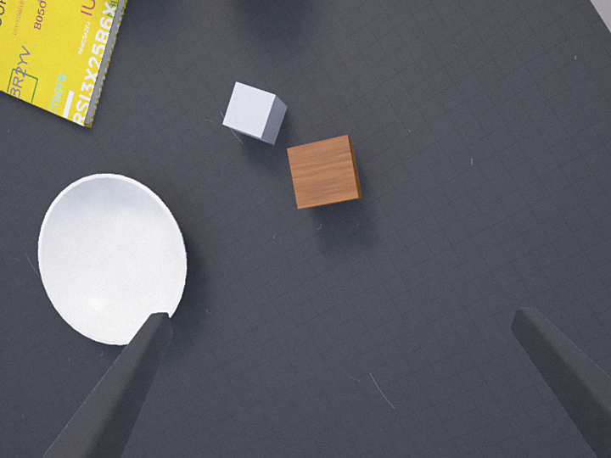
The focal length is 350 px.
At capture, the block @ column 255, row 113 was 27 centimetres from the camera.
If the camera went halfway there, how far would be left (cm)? Going by the figure you gave, it's 13.5 cm.
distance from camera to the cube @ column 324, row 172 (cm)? 25.1 cm from the camera.
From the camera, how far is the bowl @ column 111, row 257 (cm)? 34.3 cm.
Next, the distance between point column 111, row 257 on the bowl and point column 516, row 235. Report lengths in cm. 35.7 cm
